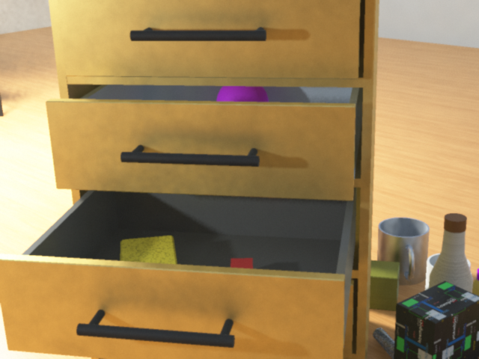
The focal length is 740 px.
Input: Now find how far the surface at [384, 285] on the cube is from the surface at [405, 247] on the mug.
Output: 0.1 m
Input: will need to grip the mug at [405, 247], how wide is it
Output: 0.09 m
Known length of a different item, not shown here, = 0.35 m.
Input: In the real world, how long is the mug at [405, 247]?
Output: 0.13 m
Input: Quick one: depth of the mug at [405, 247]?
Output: 1.3 m
